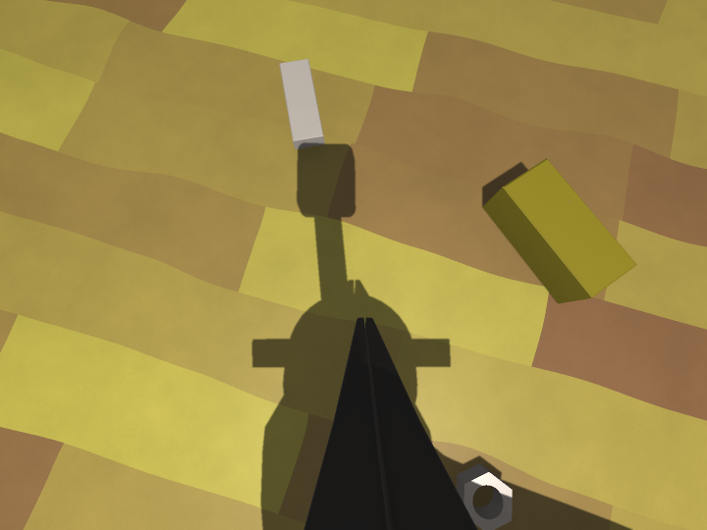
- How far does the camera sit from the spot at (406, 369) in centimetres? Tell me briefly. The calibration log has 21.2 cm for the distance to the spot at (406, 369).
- According to the information above, 21.2 cm.
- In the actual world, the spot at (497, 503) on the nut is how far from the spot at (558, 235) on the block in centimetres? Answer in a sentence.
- It comes to 15.3 cm.
